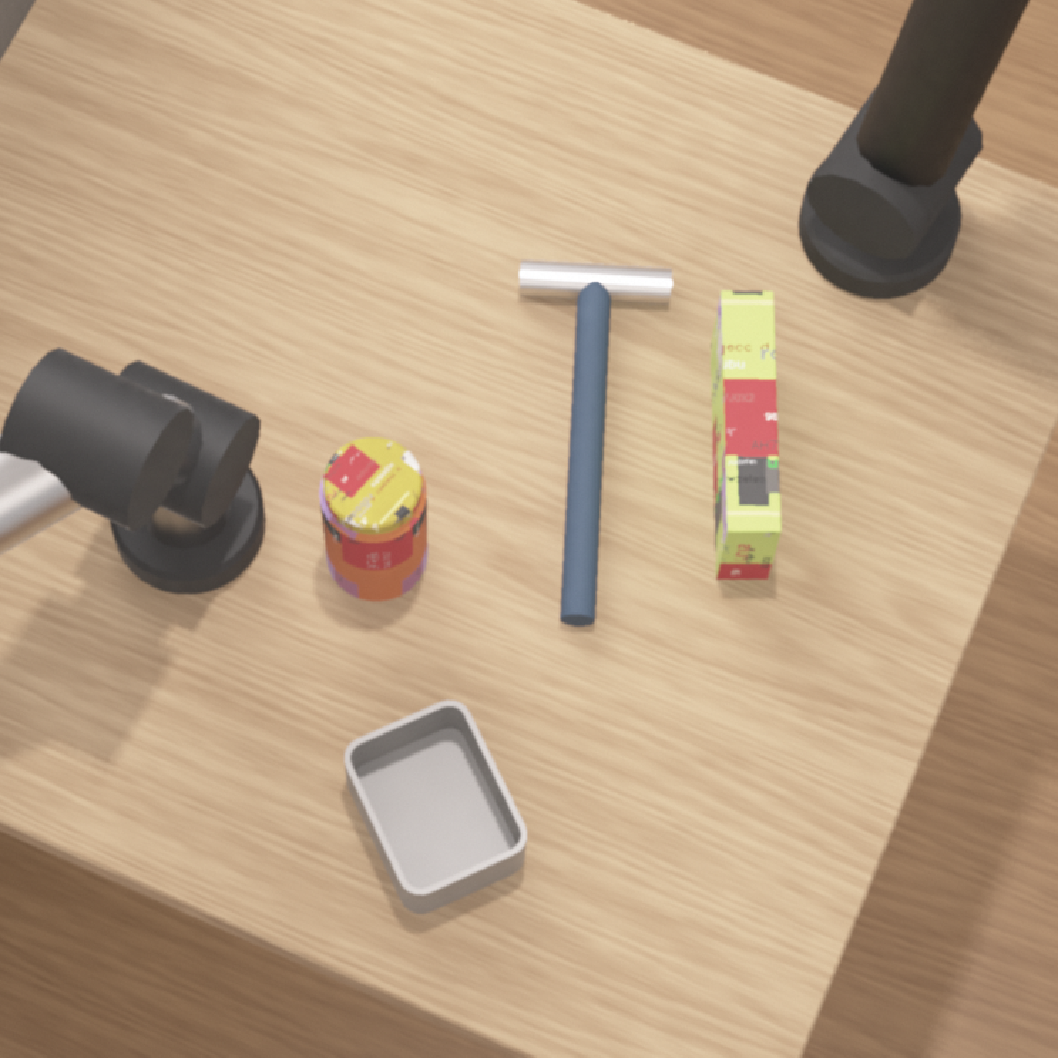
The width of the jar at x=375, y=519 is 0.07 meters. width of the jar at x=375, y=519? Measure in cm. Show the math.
Physical size = 7.0 cm (given)
Answer: 7.0 cm
